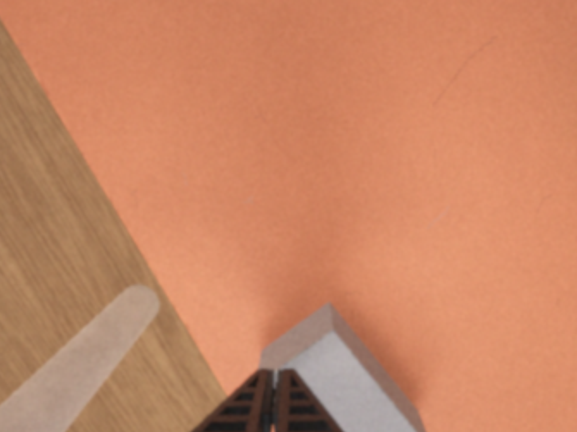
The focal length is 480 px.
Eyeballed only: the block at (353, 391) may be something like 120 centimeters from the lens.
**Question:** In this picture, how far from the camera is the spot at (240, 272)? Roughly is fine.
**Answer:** 19 centimeters.

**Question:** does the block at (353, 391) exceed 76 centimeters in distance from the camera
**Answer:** No.

